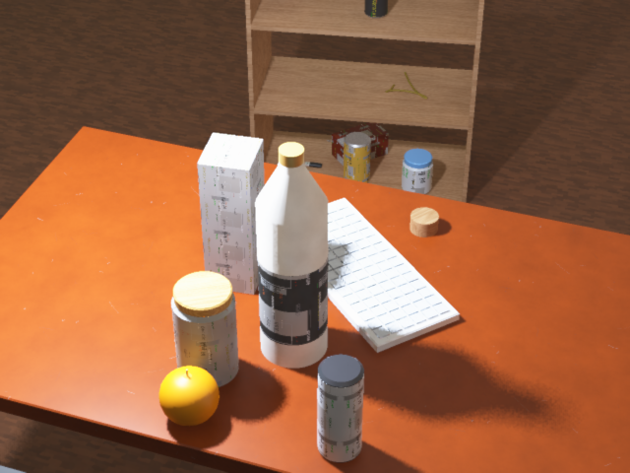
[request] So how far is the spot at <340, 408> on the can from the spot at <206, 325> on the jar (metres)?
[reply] Roughly 0.2 m.
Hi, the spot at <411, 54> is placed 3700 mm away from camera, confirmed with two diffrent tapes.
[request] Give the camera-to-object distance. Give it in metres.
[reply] According to the information above, 3.7 m.
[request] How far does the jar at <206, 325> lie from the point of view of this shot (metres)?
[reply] It's 1.55 m away.
